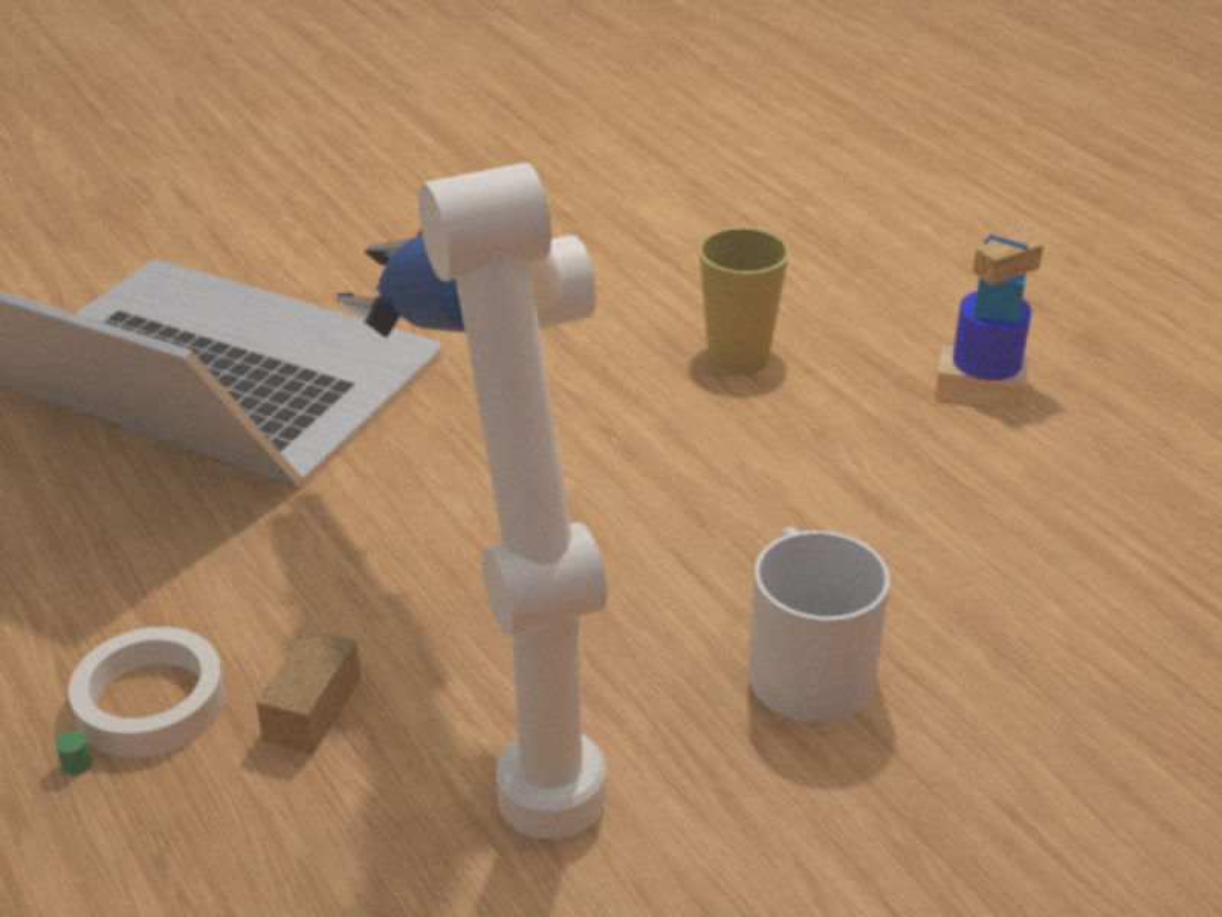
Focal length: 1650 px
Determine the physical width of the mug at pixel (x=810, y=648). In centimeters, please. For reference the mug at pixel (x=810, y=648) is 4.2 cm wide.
In reality, the mug at pixel (x=810, y=648) is 4.2 cm wide.
